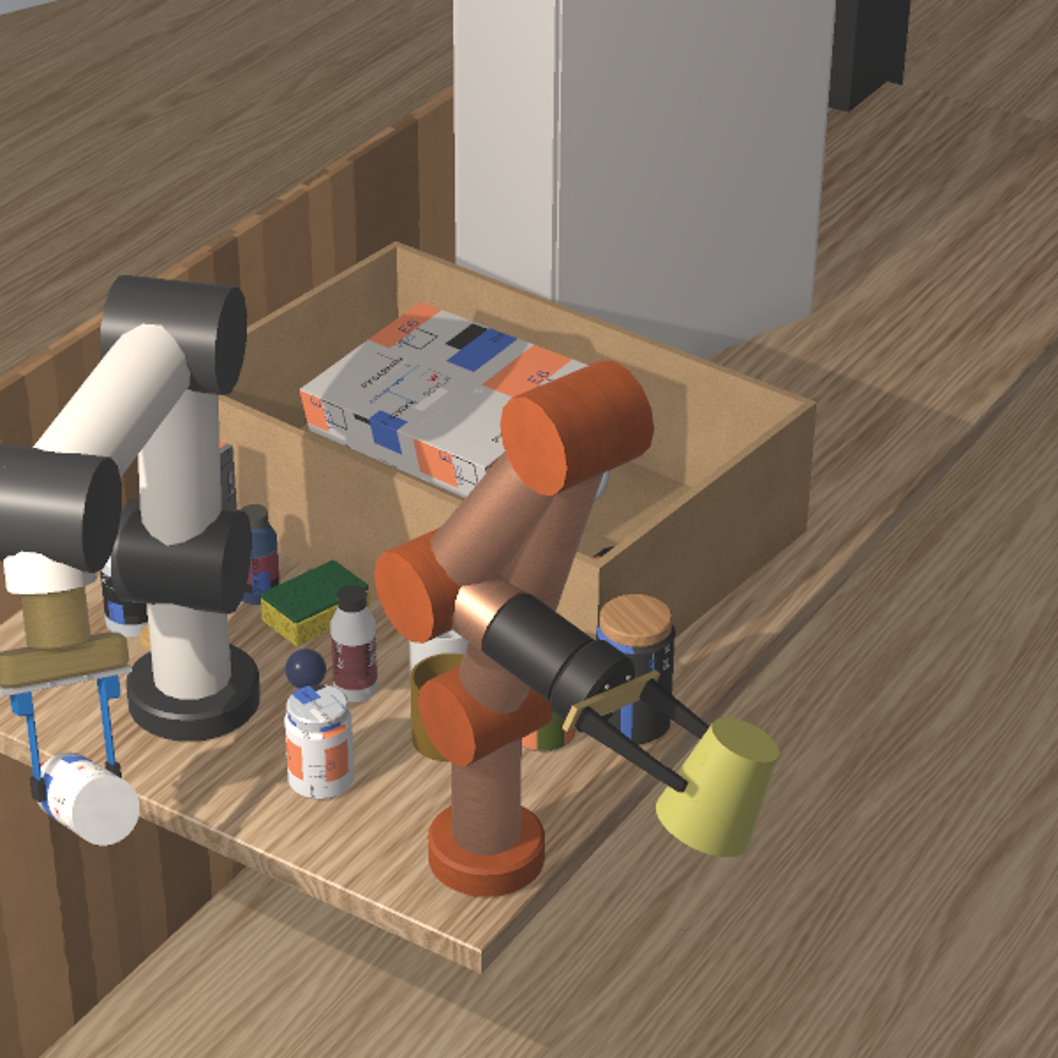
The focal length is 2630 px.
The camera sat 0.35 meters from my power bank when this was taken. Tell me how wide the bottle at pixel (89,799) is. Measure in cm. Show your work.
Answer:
Depth ~ 229.9 cm
Edges: (67, 825), (104, 769)
Apparent span = sqrt((104 - 67)**2 + (825 - 769)**2) = 67 px
True span = depth * apparent span / focal length = 229.9 * 67 / 2630 = 5.9 cm
